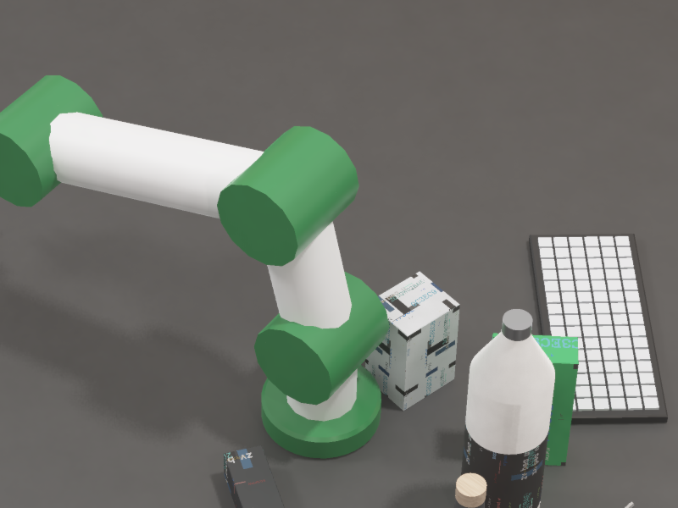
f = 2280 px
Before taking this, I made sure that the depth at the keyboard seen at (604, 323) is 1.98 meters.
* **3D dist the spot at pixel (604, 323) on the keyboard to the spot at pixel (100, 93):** 0.56 meters
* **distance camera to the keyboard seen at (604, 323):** 1.98 meters
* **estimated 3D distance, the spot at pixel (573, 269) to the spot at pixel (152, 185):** 0.43 meters
